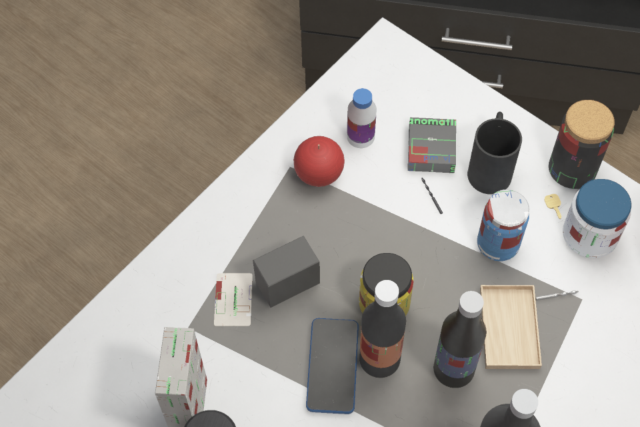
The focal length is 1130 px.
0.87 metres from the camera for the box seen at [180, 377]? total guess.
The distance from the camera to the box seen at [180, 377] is 1.43 metres.
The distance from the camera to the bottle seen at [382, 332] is 1.49 metres.
